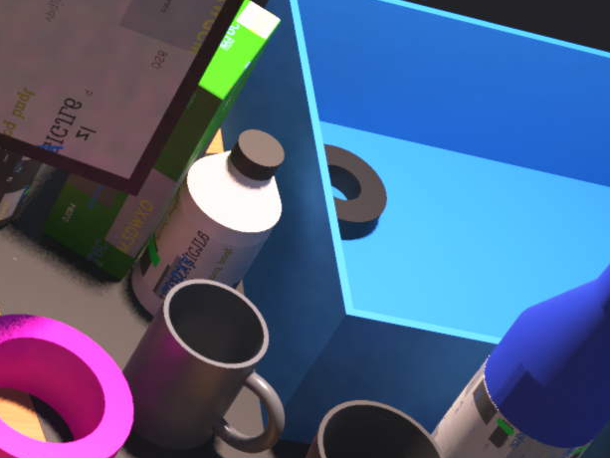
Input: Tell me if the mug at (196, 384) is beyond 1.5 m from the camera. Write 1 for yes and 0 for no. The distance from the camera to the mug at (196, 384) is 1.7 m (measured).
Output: 1.
